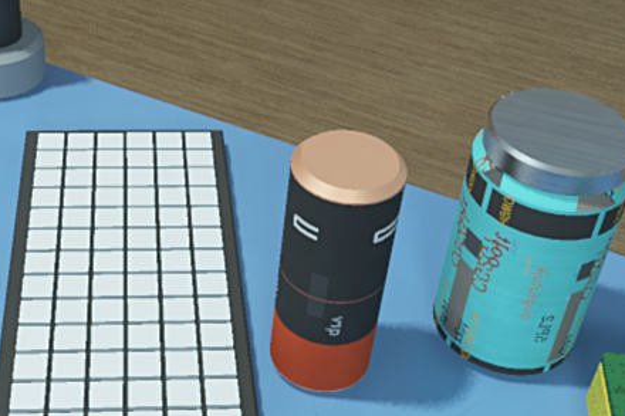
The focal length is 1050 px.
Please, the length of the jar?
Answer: Probably 5.9 in.
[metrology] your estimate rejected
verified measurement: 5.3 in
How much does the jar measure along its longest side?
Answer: It's 5.3 in long.
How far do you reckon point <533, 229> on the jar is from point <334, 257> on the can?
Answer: 3.4 in
